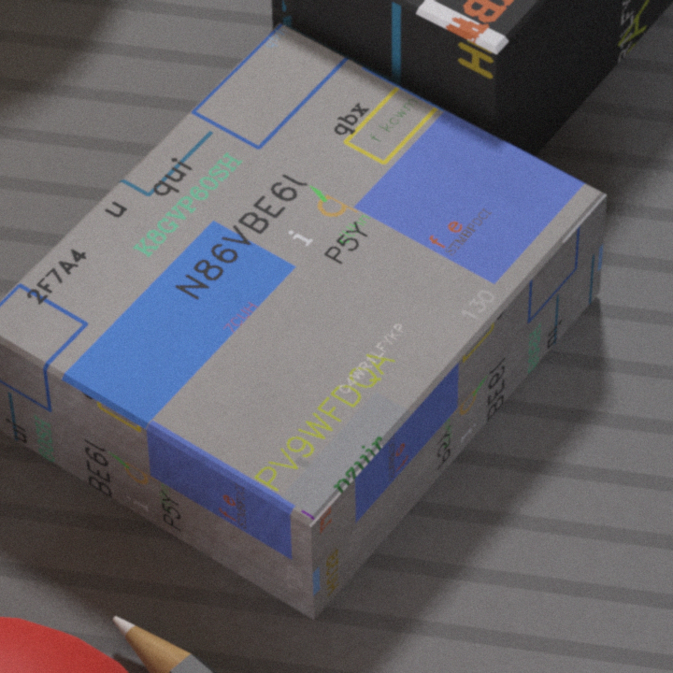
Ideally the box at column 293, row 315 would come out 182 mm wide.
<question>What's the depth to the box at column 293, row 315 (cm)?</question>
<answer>56.9 centimeters</answer>
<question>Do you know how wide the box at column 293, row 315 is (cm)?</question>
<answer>8.8 centimeters</answer>
